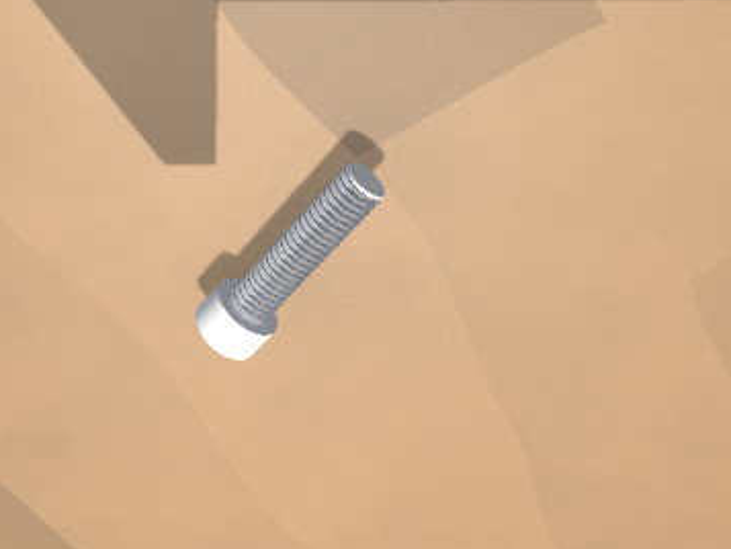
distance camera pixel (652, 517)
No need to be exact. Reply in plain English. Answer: The range from the camera to pixel (652, 517) is 22 cm.
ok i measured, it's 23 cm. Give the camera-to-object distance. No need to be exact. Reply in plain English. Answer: In camera coordinates, pixel (652, 517) has a depth of 23 cm.
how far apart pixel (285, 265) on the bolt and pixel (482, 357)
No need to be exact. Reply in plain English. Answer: Between pixel (285, 265) on the bolt and pixel (482, 357), the distance is 5 cm.
